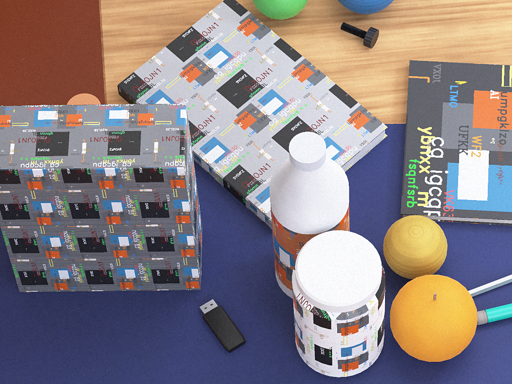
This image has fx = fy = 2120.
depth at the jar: 1.72 meters
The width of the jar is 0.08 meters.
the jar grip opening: 0.08 meters
